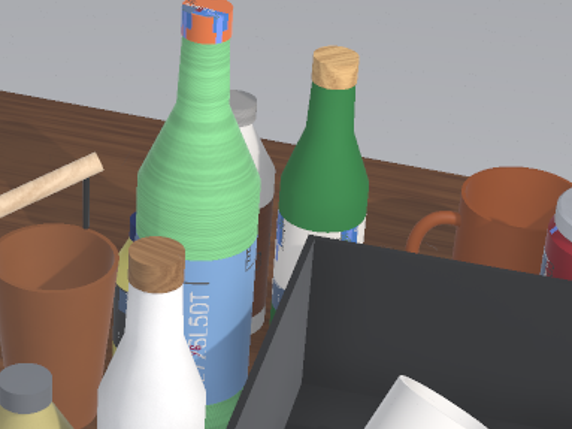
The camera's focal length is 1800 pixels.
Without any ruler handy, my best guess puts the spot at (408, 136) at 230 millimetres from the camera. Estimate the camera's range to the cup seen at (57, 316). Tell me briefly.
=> 1057 millimetres, roughly.
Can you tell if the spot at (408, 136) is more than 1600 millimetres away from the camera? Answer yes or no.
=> yes
